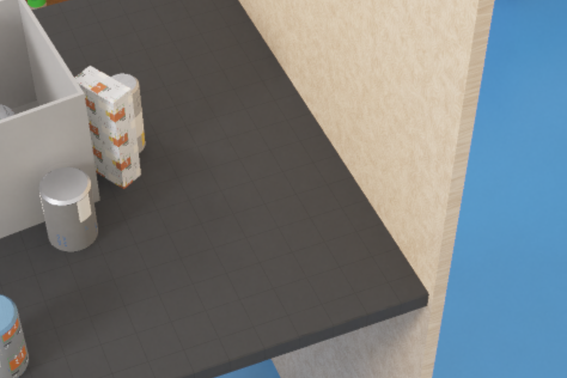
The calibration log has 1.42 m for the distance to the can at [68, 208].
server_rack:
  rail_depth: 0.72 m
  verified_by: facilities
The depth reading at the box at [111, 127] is 1.47 m.
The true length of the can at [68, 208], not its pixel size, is 0.1 m.
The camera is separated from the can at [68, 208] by 1.42 m.
